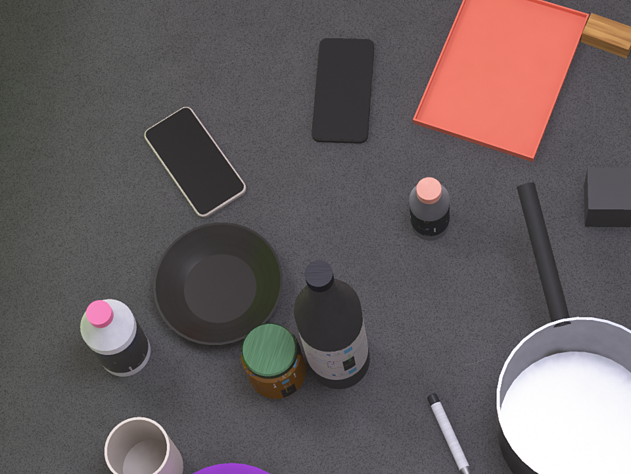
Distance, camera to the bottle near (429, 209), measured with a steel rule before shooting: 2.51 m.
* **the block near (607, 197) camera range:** 2.53 m.
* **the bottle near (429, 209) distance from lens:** 2.51 m.
